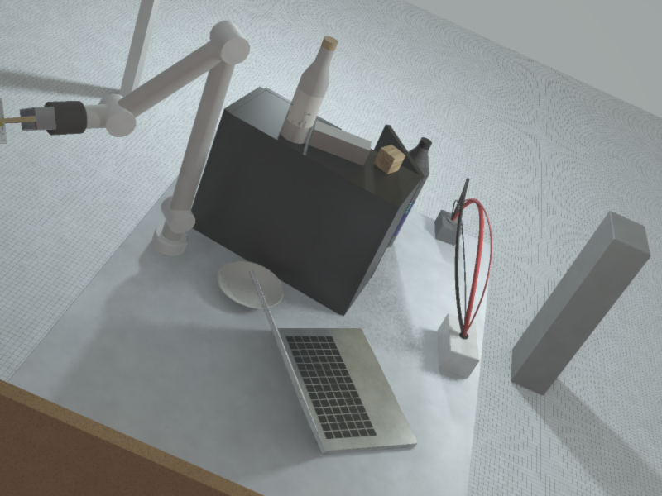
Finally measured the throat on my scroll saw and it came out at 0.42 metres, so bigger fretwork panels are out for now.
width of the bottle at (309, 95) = 0.06 metres.
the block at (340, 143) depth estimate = 1.73 metres.
